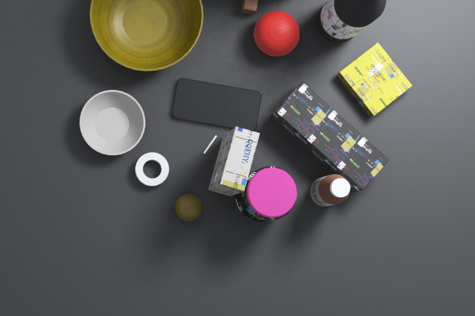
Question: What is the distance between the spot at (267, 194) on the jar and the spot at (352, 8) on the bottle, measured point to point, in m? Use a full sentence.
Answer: The distance from the spot at (267, 194) on the jar to the spot at (352, 8) on the bottle is 0.32 m.

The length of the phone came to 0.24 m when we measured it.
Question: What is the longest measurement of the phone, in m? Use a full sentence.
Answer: Along its longest axis, the phone measures 0.24 m.

